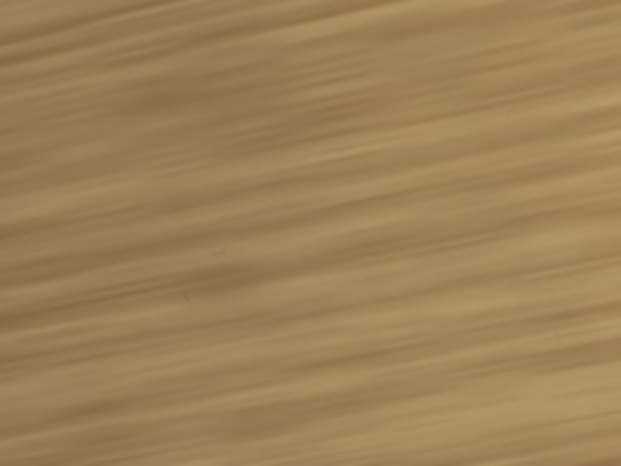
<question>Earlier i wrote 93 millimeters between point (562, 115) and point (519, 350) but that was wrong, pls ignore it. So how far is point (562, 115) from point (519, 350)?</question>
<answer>That's roughly 77 millimeters.</answer>
